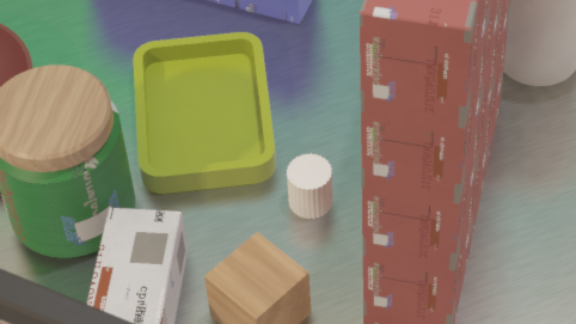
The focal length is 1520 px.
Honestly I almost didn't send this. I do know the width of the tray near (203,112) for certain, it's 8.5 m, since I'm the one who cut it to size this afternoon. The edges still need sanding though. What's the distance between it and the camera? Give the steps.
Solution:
8.5 m can't be right, so I'll go by the picture.
True size: about 8.5 cm
Endpoints: (136, 119), (269, 105)
Size in pixels = sqrt((269 - 136)^2 + (119 - 105)^2) = 134 px
Distance from the camera = focal length * true size / size in pixels = 1520 * 8.5 / 134 = 96.4 cm
